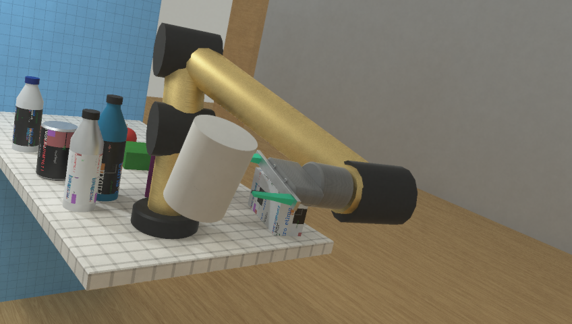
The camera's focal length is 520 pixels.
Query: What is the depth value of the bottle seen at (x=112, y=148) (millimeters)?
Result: approximately 1003 millimetres
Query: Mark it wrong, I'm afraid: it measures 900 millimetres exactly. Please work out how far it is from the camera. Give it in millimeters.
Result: 900 millimetres
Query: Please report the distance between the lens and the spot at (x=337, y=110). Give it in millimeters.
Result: approximately 4594 millimetres
